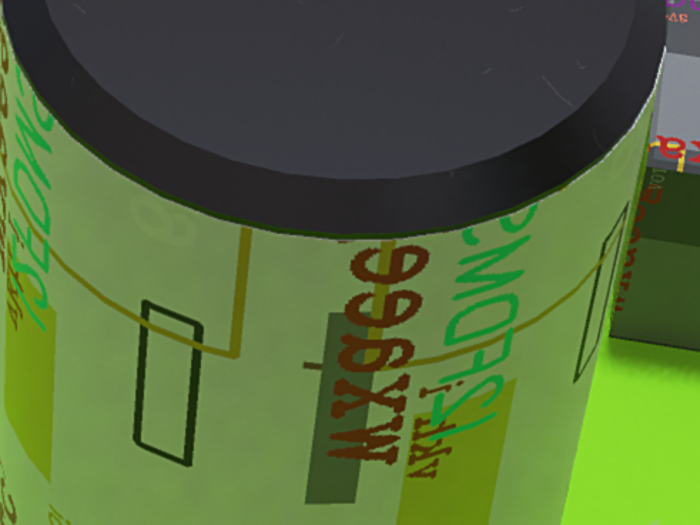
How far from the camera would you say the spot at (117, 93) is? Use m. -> 0.361 m
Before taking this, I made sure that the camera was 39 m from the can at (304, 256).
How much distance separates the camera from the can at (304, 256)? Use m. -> I think there's been a mix-up: it looks like 0.358 m, not 39 m.
